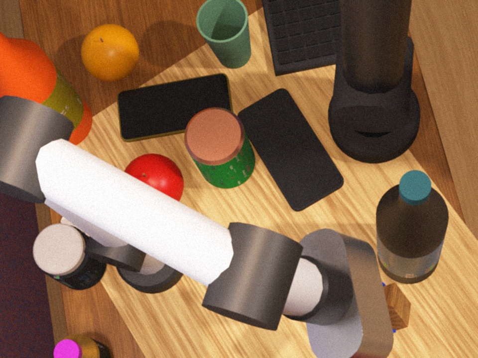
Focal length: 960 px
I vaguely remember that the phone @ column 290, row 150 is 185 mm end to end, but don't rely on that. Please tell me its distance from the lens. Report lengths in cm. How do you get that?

Actual size: about 15.9 cm
Endpoints: (260, 99), (321, 199)
Apparent size = sqrt((321 - 260)^2 + (199 - 99)^2) = 117 px
Depth = focal length * actual size / apparent size = 960 * 15.9 / 117 = 130.5 cm
